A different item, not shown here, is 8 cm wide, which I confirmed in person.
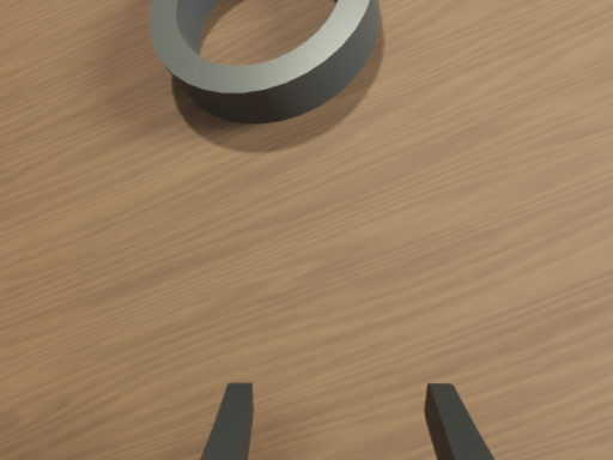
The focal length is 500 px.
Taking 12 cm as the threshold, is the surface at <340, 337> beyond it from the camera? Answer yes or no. yes
